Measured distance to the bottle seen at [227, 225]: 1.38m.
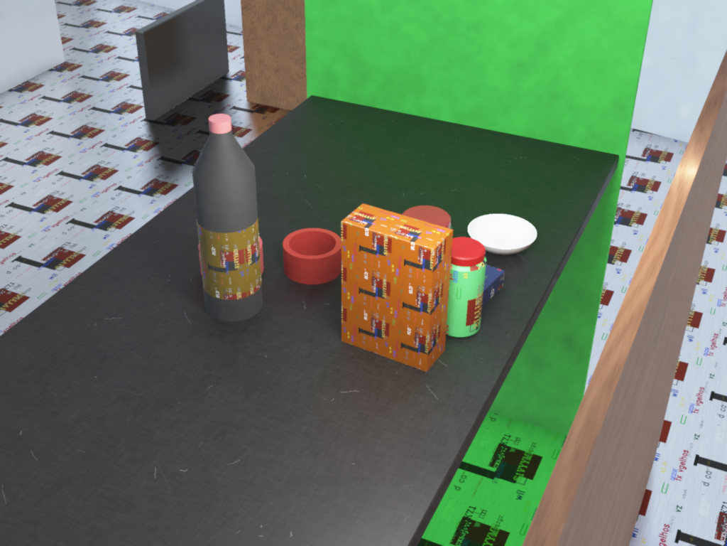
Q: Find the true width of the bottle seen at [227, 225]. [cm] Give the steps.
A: Distance ≈ 138.0 cm (as stated)
Endpoints: (197, 219), (257, 215)
Size in the image = √((257 − 197)² + (219 − 215)²) = 60 px
Focal length ≈ 970 px
True size = distance × size in the image ÷ focal length = 138.0 × 60 ÷ 970 = 8.5 cm
